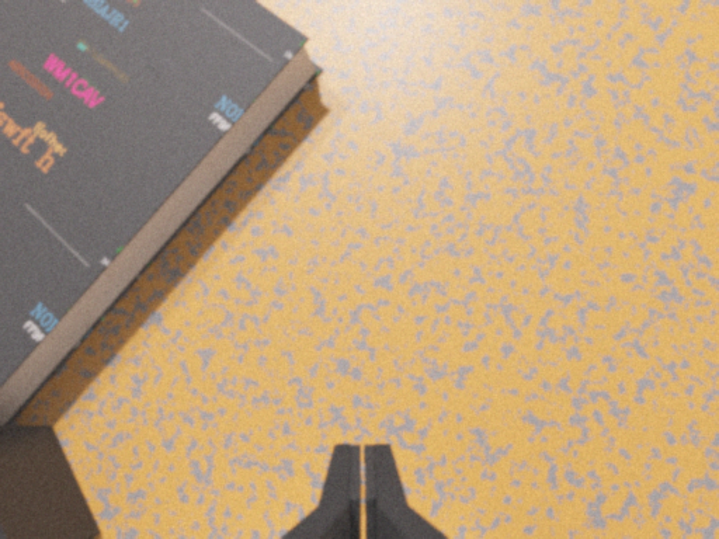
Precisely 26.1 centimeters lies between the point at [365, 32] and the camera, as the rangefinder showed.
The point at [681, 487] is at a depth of 20.3 centimeters.
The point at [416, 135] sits 24.7 centimeters from the camera.
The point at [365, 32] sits 26.1 centimeters from the camera.
